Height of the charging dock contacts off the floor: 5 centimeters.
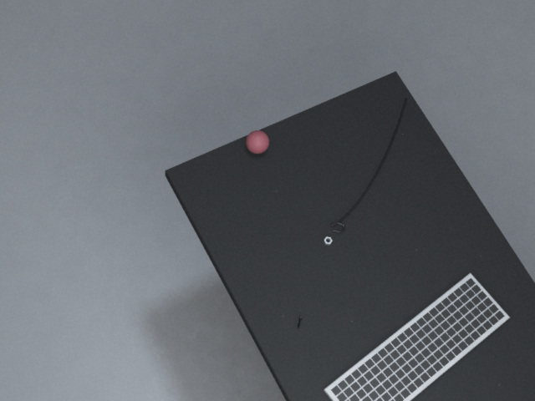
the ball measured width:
5 centimeters.
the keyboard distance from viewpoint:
208 centimeters.
